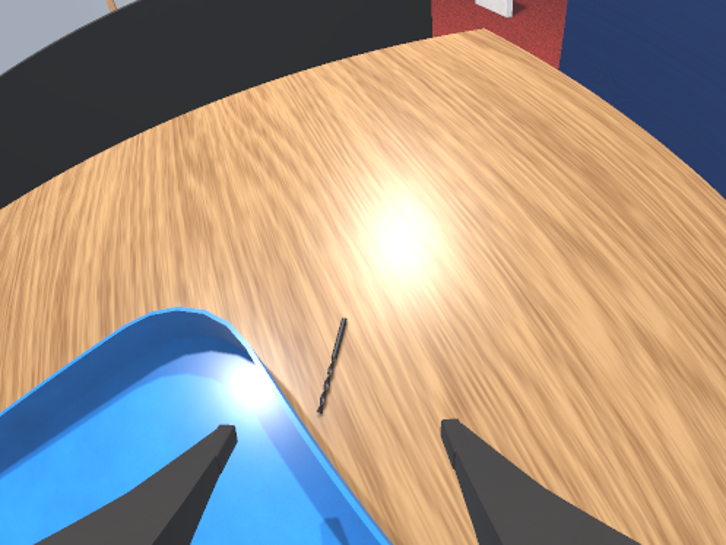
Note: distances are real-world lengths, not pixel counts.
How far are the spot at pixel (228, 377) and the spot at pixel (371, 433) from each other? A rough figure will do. 8 cm
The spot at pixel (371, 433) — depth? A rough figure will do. 19 cm
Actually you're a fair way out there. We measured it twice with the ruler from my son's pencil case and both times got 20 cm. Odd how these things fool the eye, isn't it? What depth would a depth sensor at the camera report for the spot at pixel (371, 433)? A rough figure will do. 20 cm
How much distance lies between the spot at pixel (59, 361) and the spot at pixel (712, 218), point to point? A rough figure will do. 52 cm
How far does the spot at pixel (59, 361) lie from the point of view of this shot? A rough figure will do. 24 cm
